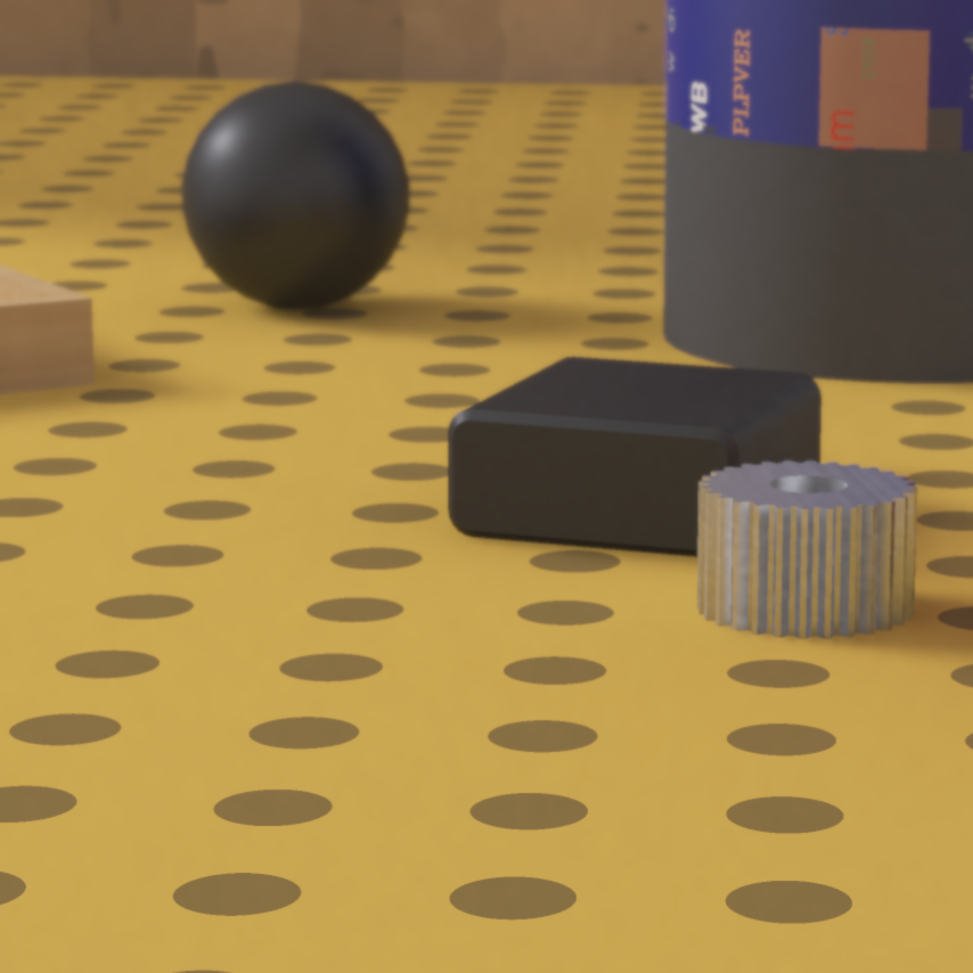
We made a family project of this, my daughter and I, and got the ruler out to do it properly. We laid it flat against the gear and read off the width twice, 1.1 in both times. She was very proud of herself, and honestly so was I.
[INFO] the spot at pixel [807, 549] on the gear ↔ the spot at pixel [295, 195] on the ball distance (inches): 9.2
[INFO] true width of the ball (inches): 1.7
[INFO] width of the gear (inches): 1.1
